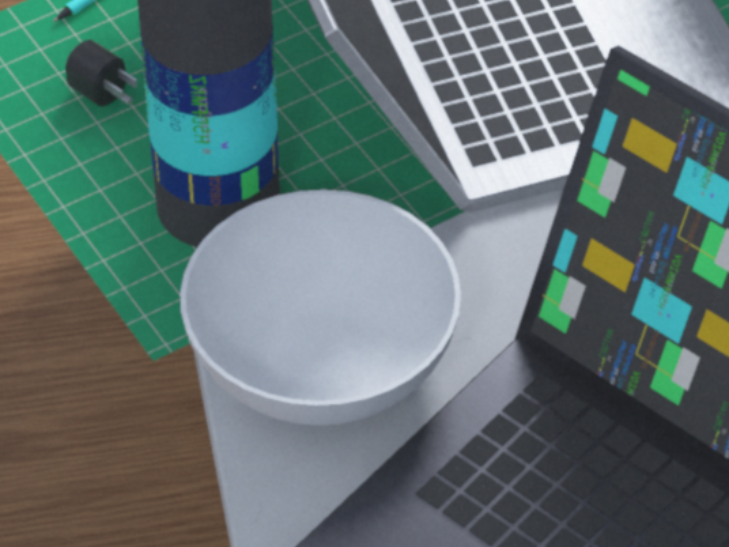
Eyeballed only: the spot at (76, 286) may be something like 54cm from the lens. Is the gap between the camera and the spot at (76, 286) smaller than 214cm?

nope

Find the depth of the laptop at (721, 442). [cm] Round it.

It's 160cm away.

